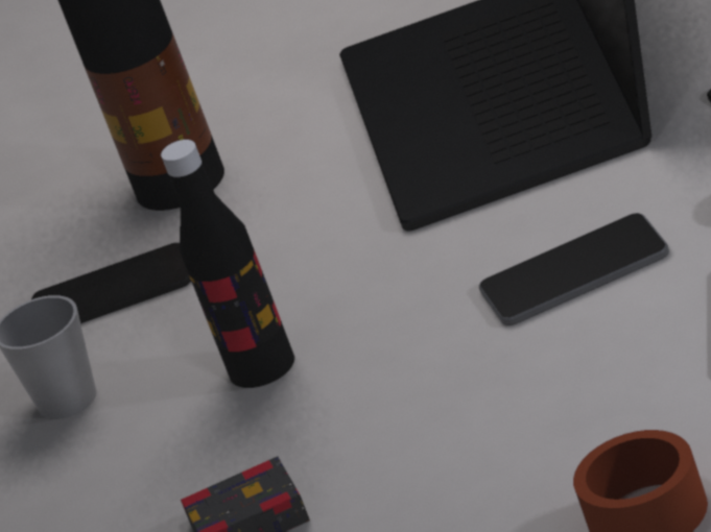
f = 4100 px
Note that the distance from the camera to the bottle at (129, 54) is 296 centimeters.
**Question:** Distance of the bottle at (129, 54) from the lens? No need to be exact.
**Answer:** The z-distance from the camera to the bottle at (129, 54) is 296 centimeters.

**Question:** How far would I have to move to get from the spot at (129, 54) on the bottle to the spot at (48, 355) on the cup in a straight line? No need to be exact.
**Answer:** The straight-line distance between the spot at (129, 54) on the bottle and the spot at (48, 355) on the cup is 27 centimeters.

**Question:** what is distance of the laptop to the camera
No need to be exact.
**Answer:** Along the camera's viewing axis, the laptop is 304 centimeters out.

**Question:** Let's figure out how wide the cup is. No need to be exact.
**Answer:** The true width of the cup is 5 centimeters.

